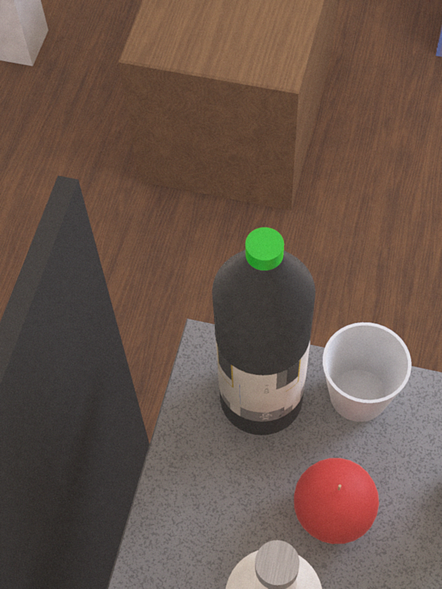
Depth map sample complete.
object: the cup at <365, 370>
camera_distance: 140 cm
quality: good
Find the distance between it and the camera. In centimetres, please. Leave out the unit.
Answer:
140
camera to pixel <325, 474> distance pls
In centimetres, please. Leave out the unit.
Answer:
123.8
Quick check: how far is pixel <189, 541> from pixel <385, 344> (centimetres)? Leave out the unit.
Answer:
36.9
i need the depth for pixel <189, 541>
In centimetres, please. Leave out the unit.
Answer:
129.9
